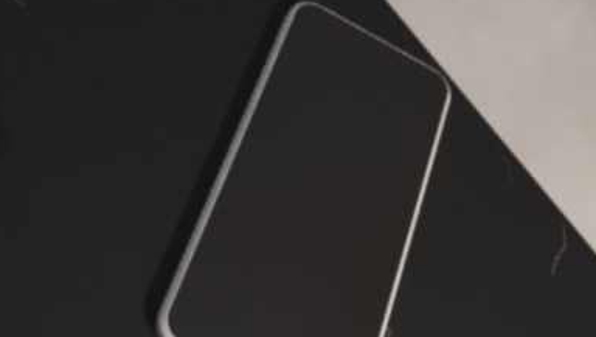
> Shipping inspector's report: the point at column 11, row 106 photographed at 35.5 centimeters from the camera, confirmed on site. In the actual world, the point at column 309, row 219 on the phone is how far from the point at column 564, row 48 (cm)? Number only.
23.7
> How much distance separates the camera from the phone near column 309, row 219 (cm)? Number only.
38
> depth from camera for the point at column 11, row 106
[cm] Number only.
35.5
